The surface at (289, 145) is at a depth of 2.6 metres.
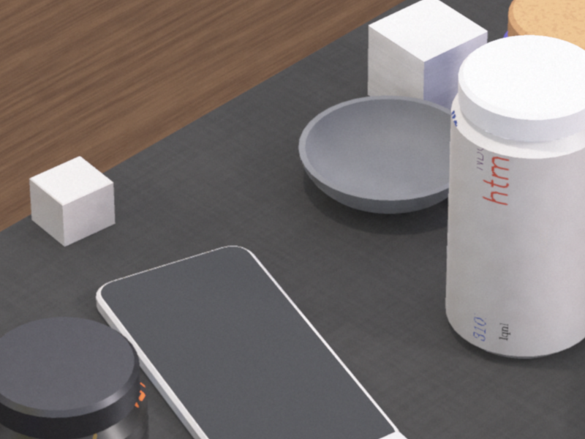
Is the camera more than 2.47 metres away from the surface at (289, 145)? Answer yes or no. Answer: yes
